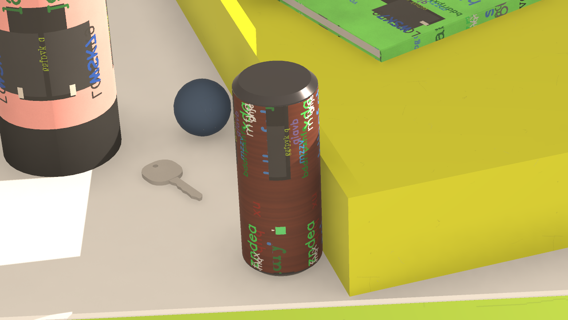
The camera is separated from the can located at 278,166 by 92.2 centimetres.
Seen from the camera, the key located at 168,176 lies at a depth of 107.1 centimetres.
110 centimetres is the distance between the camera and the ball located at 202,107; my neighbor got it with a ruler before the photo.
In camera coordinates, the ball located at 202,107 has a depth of 110 centimetres.
